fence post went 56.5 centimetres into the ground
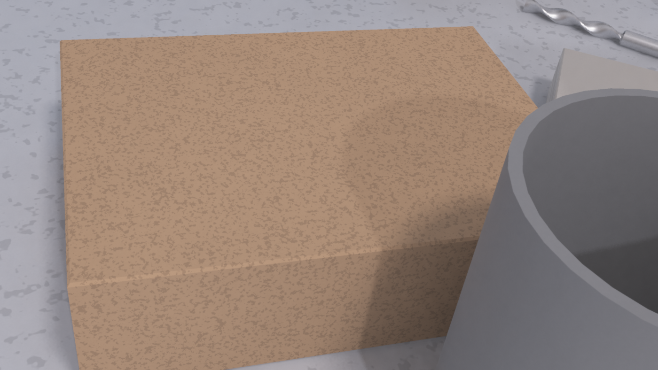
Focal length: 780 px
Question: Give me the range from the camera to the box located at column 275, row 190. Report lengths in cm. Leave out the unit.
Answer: 23.4

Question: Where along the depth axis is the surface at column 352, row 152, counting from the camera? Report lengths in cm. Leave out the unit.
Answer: 25.2

